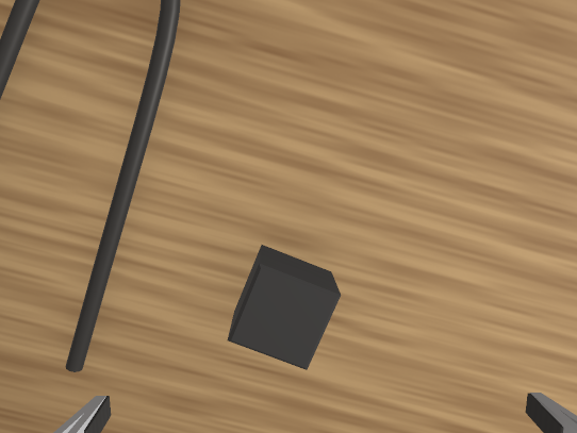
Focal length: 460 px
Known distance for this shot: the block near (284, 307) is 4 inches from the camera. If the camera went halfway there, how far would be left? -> 2 inches
